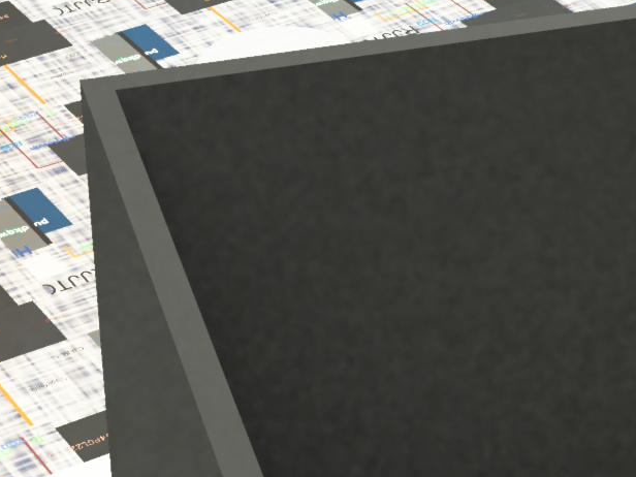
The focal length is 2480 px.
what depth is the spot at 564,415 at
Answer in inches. 25.9 in.
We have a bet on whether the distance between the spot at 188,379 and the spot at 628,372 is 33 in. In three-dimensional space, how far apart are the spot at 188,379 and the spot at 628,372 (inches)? 8.3 in.
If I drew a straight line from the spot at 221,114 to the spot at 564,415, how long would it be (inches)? 5.5 in.
